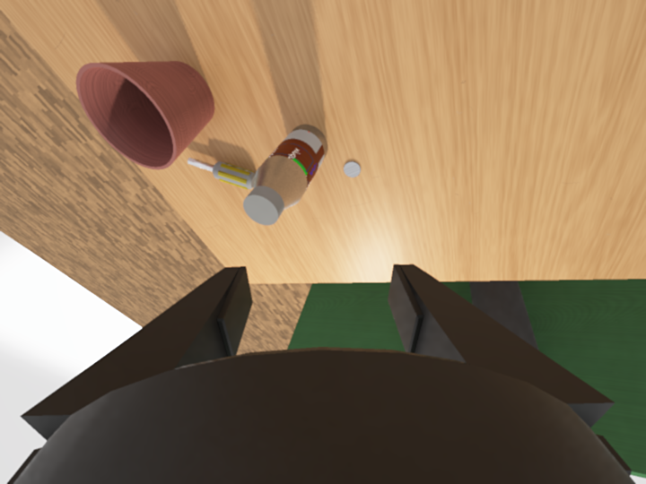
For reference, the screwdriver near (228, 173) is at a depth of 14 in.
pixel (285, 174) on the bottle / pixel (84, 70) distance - 7.7 in
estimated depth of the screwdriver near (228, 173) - 14 in
